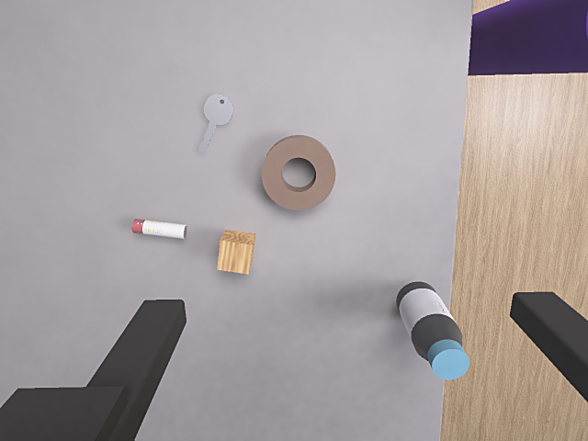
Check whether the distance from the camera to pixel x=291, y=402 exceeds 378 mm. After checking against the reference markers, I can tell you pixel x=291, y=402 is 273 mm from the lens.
no
